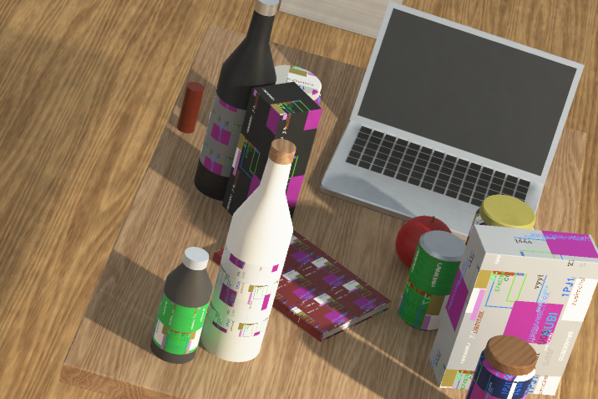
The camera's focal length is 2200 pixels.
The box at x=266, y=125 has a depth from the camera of 9.6 feet.
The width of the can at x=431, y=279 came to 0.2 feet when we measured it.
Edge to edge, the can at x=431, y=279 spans 0.2 feet.
